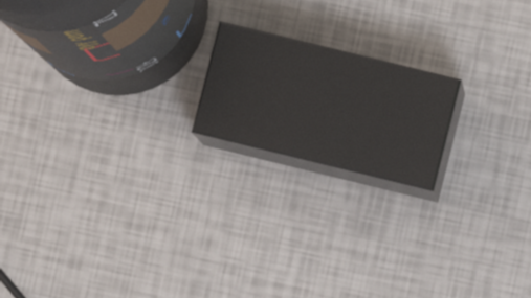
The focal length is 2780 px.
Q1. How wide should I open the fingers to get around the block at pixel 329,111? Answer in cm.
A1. 5.1 centimetres

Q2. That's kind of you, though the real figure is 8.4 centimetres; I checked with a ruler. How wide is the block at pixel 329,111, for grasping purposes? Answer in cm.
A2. 8.4 centimetres

